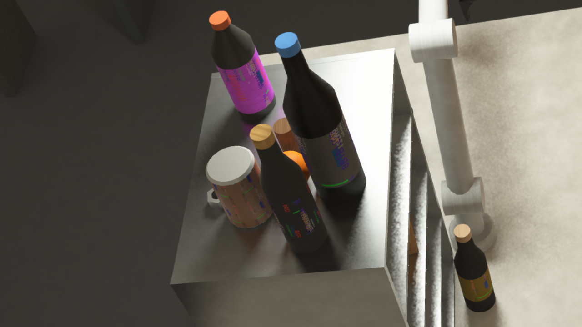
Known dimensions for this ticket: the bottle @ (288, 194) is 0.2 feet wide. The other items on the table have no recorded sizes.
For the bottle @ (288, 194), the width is 0.2 feet.
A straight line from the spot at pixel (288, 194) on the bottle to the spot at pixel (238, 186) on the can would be 0.4 feet long.
